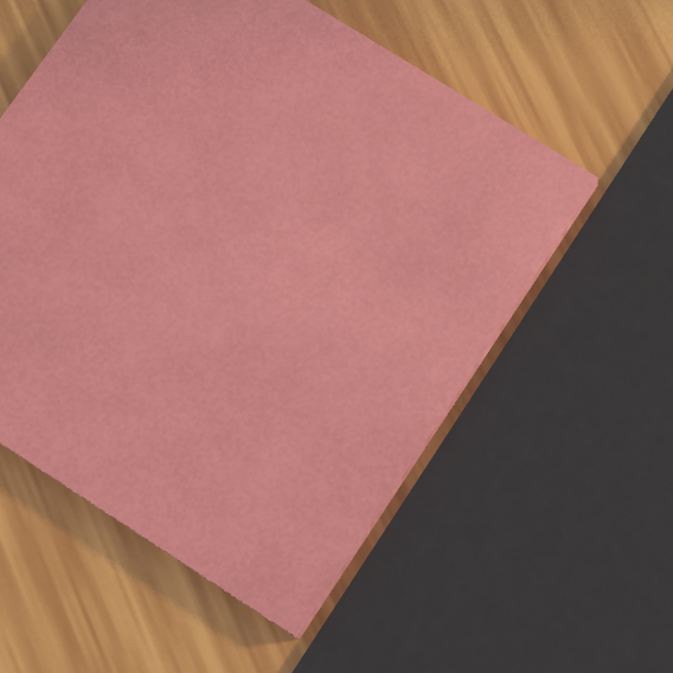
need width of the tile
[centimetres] 8 centimetres.
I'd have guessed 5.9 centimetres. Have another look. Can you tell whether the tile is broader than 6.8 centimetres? Yes.
